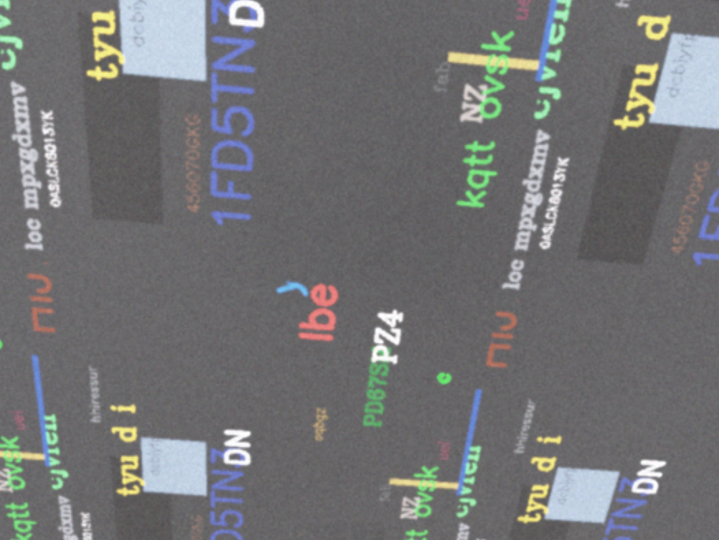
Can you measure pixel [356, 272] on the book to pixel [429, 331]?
0.8 in.
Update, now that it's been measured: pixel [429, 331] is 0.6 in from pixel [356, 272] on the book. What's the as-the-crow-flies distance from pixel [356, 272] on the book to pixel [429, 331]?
0.6 in.
